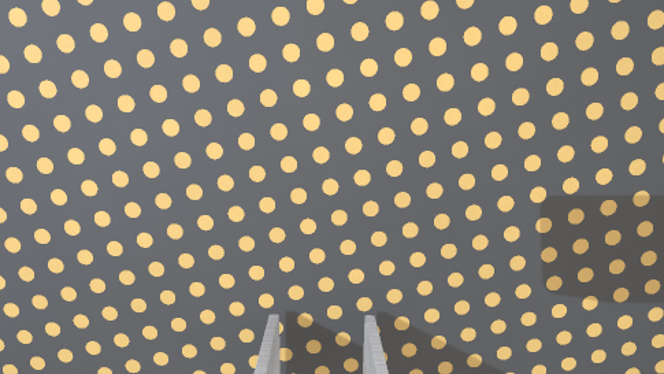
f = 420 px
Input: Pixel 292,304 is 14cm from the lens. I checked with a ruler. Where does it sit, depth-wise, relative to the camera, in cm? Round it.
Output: Depth: 14cm.
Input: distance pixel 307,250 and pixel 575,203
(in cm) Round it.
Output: Straight line: 9cm.
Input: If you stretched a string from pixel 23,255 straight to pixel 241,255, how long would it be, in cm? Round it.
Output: Straight line: 7cm.
